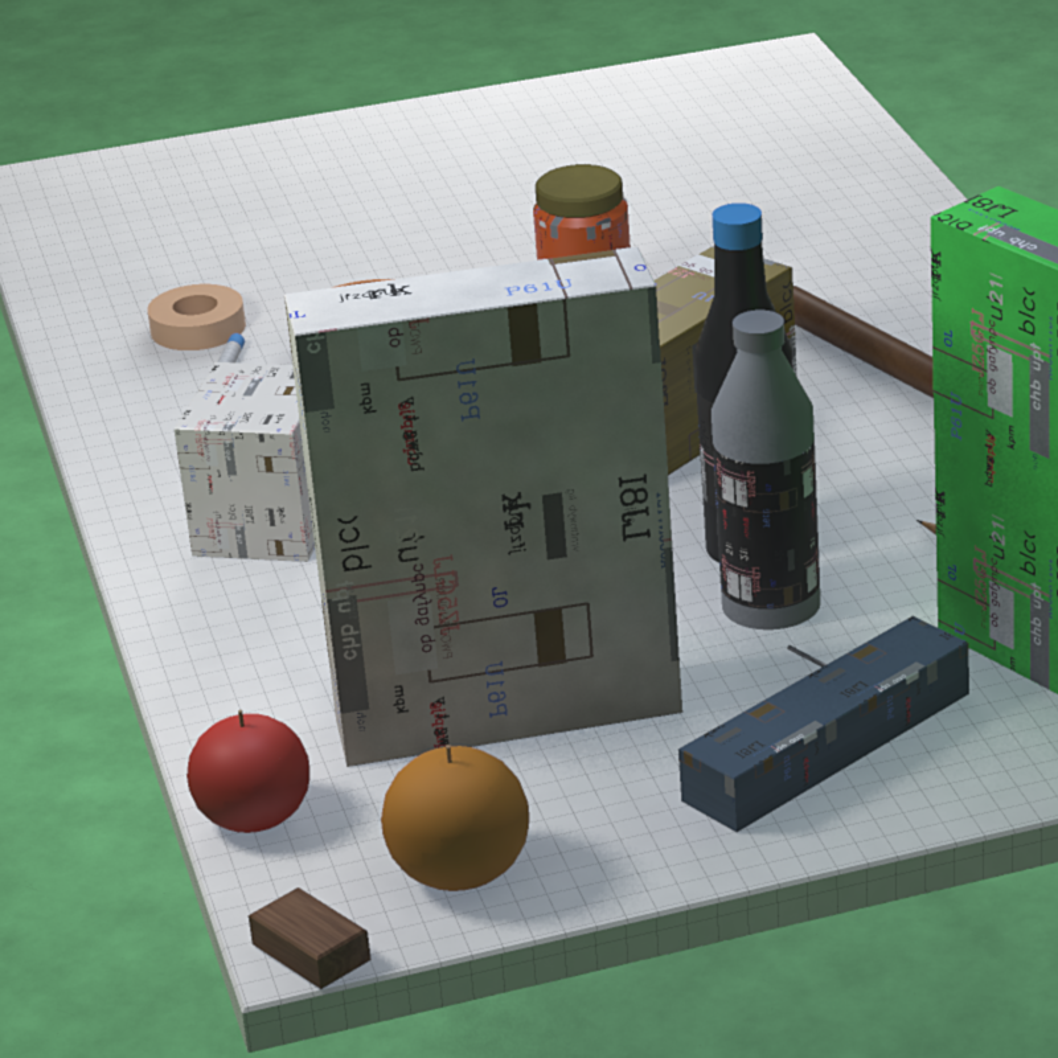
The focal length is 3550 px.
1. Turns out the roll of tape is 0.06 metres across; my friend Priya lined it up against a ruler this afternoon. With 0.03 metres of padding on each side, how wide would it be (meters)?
That comes to 0.12 metres.
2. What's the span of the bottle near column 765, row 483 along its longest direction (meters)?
It's 0.18 metres long.
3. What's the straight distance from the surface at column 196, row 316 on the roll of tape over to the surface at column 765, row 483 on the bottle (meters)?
It comes to 0.53 metres.
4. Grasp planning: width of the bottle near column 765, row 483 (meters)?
0.05 metres
